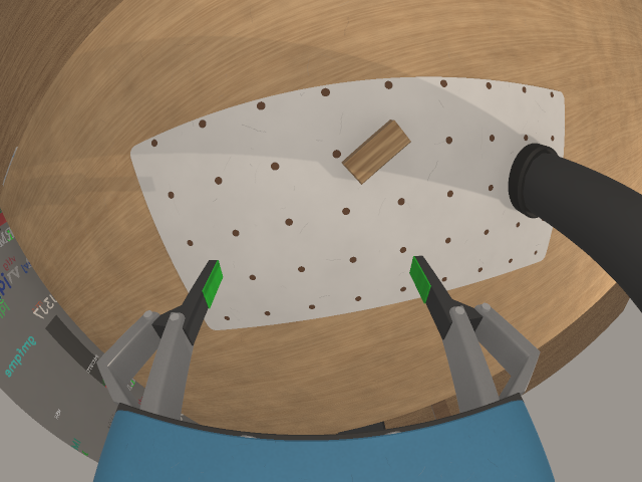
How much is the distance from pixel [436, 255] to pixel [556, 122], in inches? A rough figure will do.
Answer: I'd say 9 in.
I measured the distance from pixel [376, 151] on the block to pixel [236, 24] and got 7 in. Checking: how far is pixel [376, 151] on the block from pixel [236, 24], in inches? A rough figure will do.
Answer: It comes to 7 in.
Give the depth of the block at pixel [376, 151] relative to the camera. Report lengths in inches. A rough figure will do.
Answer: 8 in.
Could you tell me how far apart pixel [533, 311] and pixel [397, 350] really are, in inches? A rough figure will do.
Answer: Straight line: 12 in.
